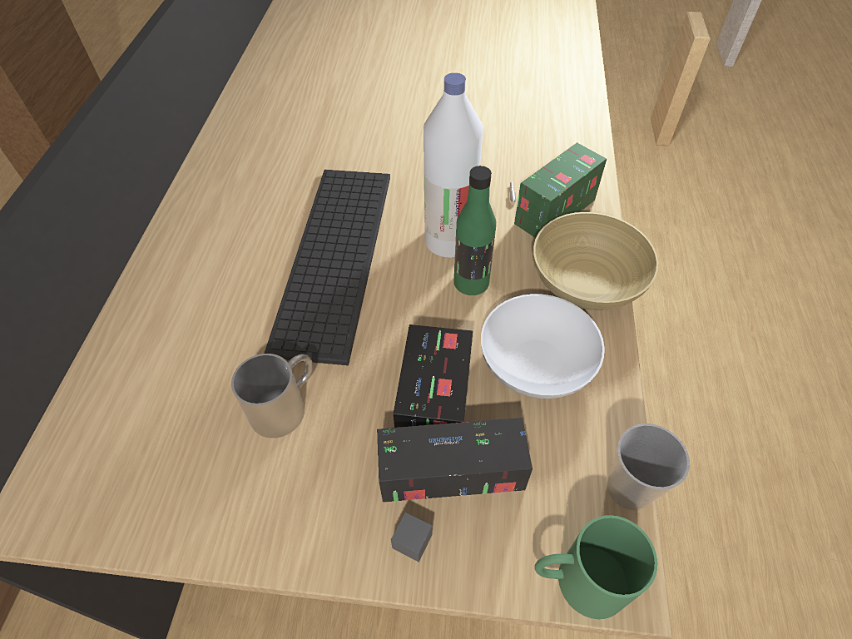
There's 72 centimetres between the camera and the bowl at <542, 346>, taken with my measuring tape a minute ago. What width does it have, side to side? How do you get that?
Distance ≈ 72.0 cm (as stated)
Opposite edges: (482, 346), (603, 346)
Apparent span = 603 − 482 = 121 px
Focal length ≈ 590 px
True span = distance × apparent span ÷ focal length = 72.0 × 121 ÷ 590 = 14.8 cm
